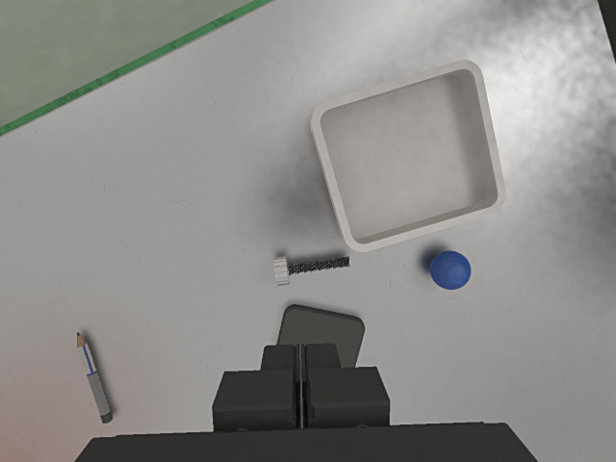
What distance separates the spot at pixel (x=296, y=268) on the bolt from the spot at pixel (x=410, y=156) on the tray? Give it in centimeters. 13.2
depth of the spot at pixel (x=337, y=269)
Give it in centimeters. 34.3
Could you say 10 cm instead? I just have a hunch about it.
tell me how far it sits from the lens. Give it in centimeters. 34.3
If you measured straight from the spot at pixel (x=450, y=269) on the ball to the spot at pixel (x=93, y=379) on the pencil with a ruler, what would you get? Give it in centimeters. 32.1
